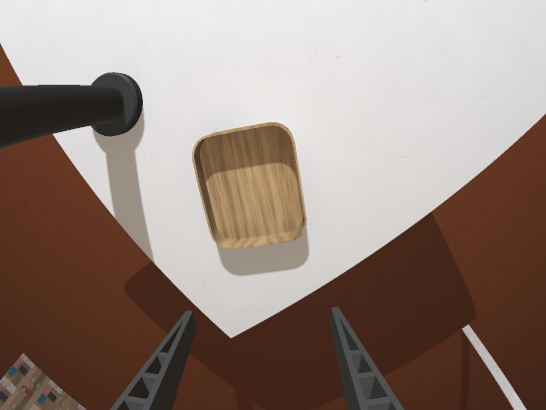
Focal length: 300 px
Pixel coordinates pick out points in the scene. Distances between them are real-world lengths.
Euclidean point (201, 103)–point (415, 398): 208 centimeters.
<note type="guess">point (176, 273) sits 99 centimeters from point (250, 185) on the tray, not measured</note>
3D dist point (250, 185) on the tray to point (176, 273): 19 centimeters.
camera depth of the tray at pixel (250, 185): 40 centimeters.
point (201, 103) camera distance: 37 centimeters.
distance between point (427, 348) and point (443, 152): 145 centimeters.
